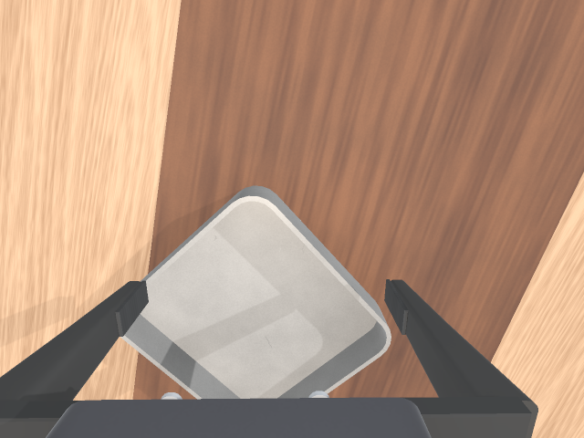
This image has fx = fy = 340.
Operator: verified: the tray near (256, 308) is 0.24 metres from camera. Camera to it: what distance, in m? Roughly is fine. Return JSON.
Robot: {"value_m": 0.24}
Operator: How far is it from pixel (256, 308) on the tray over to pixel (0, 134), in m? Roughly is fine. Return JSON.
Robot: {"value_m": 0.19}
